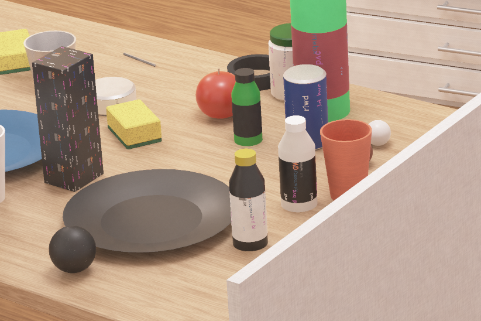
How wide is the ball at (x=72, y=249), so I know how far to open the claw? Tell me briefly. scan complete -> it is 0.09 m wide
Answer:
0.09 m wide.
